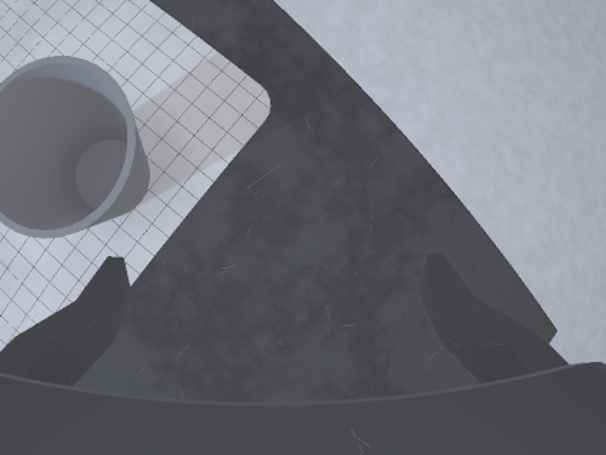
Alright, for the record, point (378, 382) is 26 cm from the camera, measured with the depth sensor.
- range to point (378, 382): 26 cm.
